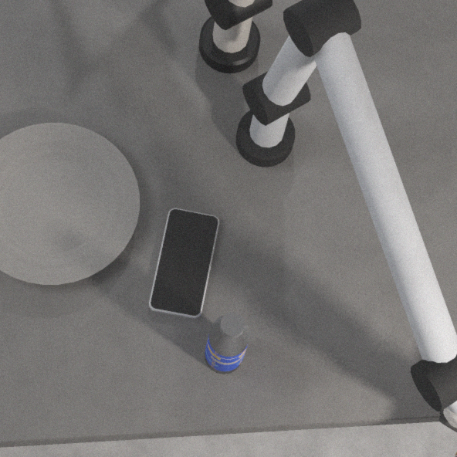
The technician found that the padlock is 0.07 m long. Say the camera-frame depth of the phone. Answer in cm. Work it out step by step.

Actual size ~ 14.3 cm
Edge pixels: (174, 314), (194, 212)
Apparent size = sqrt((194 - 174)**2 + (314 - 212)**2) = 104 px
Focal length ~ 1600 px
Distance from the camera = focal length * actual size / apparent size = 1600 * 14.3 / 104 = 220.0 cm
